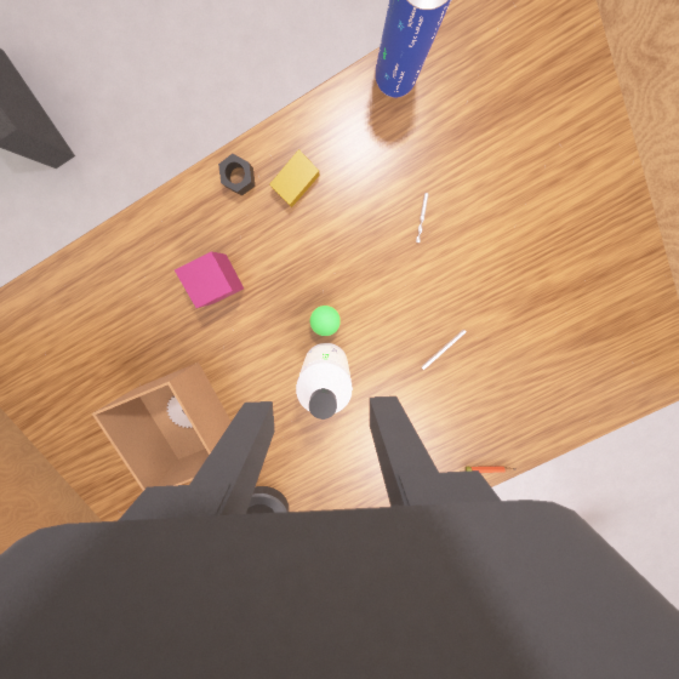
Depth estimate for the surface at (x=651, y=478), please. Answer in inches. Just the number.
60.7

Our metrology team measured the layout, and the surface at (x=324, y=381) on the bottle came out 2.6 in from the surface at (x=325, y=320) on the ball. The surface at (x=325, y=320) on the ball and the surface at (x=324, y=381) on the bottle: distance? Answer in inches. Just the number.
2.6

